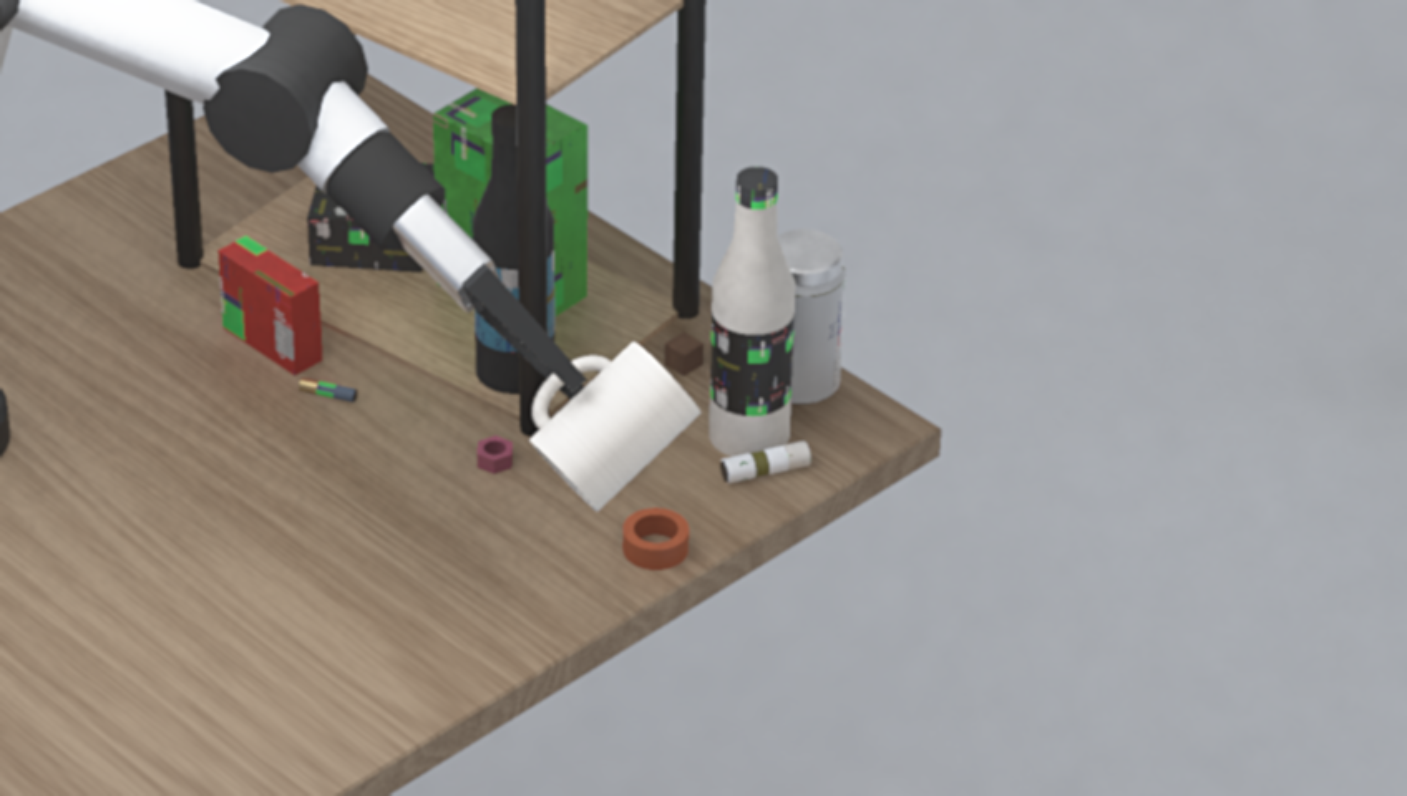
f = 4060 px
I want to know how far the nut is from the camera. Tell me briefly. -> Around 2.97 m.
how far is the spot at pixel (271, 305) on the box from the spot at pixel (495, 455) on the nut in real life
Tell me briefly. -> About 0.22 m apart.
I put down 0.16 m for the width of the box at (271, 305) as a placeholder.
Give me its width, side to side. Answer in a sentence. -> I'd estimate 0.1 m.
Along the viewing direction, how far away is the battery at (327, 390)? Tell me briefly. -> Looks like 3.04 m.
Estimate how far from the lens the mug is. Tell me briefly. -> Depth: 2.68 m.
